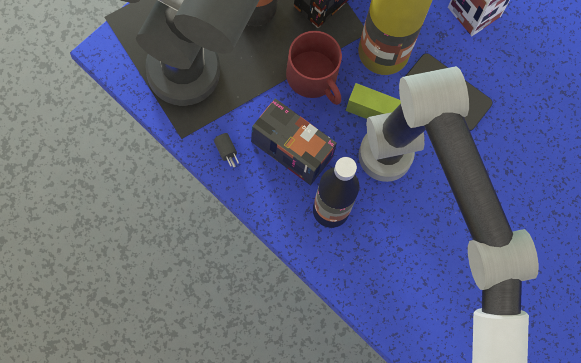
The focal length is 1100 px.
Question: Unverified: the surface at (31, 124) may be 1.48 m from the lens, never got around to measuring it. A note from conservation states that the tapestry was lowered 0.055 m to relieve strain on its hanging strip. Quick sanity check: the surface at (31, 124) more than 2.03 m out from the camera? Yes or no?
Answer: Yes

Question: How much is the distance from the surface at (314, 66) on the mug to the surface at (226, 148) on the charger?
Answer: 0.22 m

